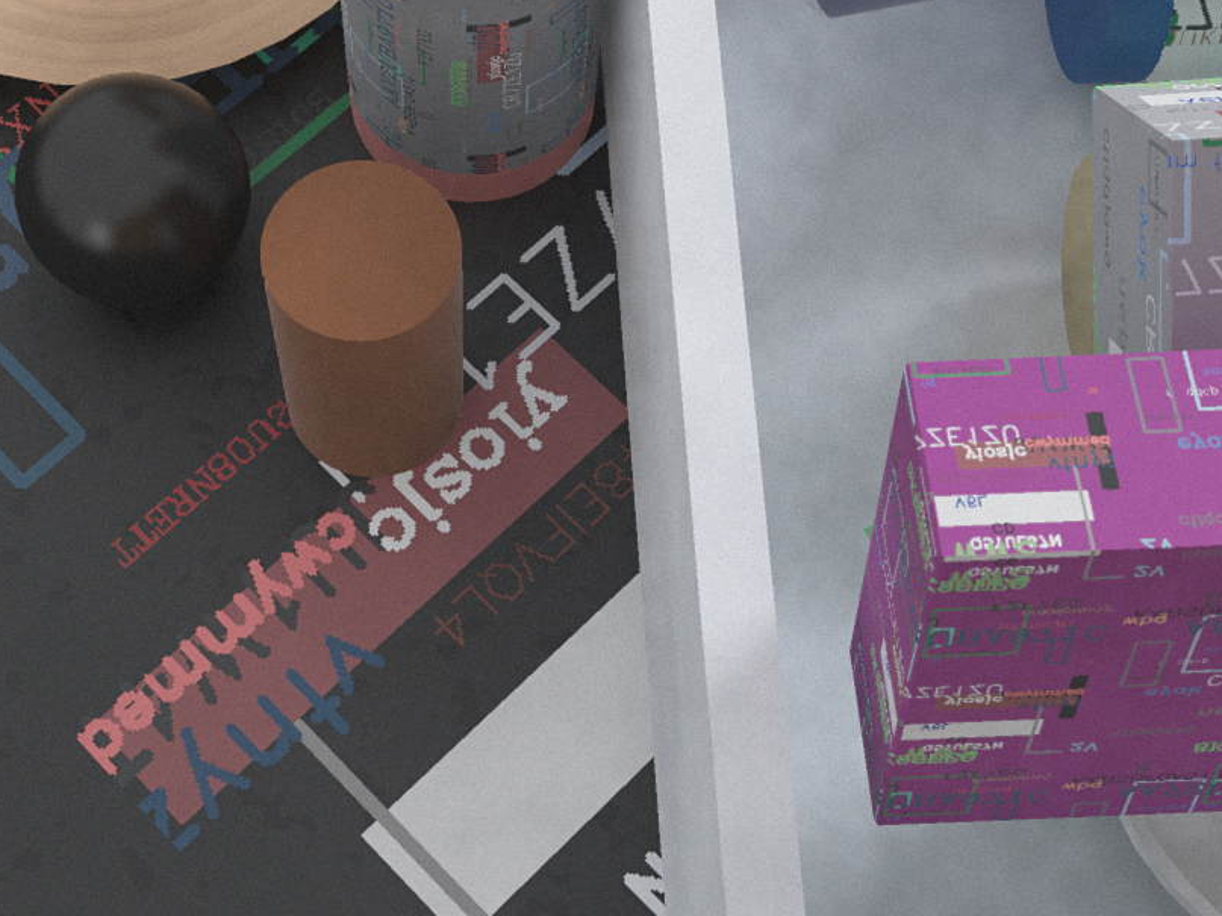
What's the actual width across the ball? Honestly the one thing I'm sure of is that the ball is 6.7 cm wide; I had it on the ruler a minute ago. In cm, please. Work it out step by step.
Real size ≈ 6.7 cm (as stated)
There's nothing to calculate: the width is 6.7 cm.
